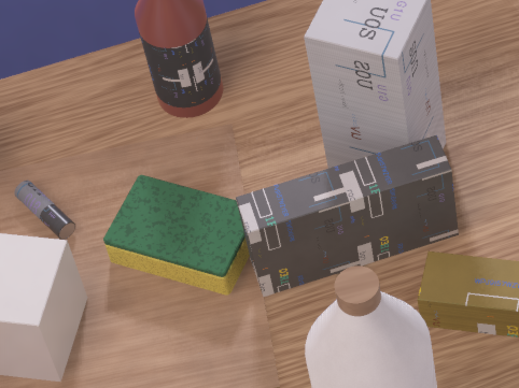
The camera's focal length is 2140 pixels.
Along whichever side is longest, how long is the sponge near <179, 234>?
0.12 metres

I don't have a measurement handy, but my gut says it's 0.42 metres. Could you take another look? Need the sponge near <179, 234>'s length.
0.12 metres

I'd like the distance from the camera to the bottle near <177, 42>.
1.85 metres

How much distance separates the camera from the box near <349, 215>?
1.75 metres

